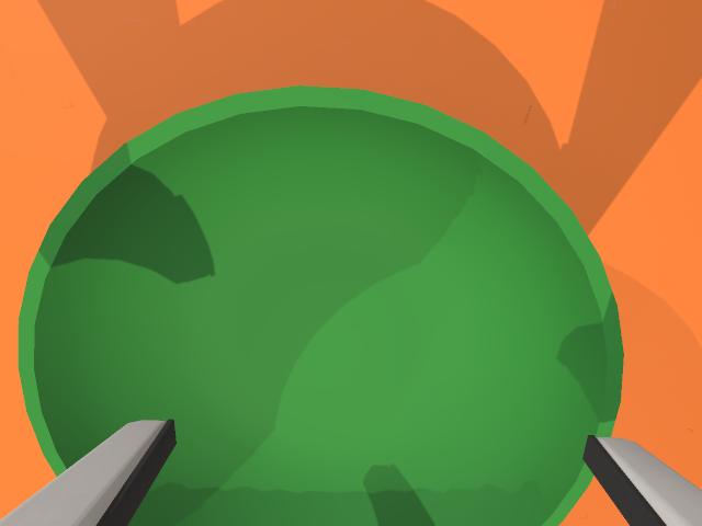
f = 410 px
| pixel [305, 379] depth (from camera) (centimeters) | 10.9 |
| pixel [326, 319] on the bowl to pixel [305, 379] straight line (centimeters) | 1.8 |
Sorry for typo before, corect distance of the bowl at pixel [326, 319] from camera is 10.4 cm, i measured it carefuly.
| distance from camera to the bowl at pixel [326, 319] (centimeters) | 10.4 |
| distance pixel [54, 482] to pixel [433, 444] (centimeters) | 8.3 |
